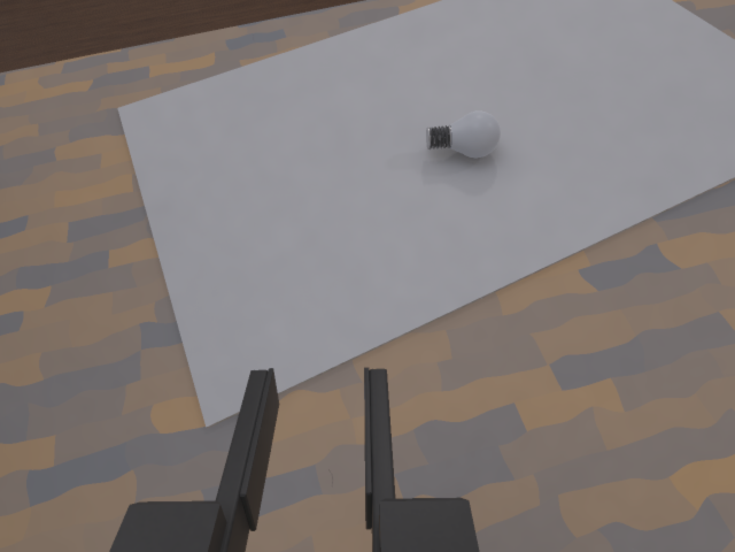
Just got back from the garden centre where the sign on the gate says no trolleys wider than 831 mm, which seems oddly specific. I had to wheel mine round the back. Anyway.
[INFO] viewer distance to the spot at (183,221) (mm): 329
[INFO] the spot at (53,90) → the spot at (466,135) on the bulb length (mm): 388
